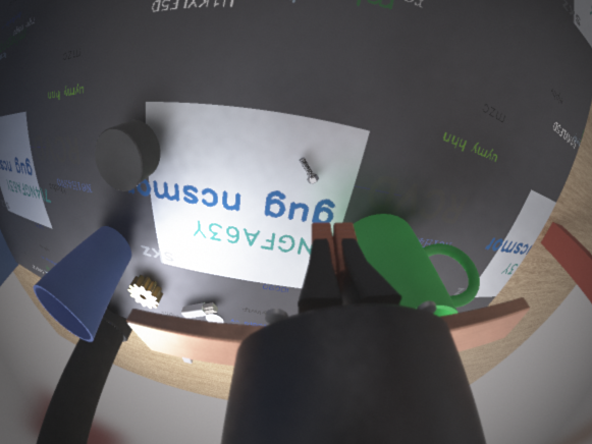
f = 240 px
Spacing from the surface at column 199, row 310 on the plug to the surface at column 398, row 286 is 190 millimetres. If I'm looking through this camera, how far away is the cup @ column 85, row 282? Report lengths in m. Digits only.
0.128
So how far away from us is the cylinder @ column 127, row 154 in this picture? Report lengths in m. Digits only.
0.119
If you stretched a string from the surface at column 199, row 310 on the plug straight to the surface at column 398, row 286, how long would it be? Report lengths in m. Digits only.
0.19
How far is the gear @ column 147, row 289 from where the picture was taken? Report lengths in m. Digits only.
0.204
